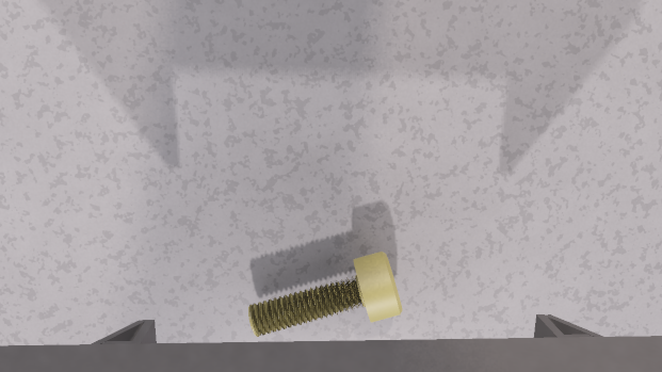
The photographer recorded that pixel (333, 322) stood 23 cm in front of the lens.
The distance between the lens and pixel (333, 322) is 23 cm.
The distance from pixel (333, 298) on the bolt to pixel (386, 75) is 9 cm.
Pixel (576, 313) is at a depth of 23 cm.
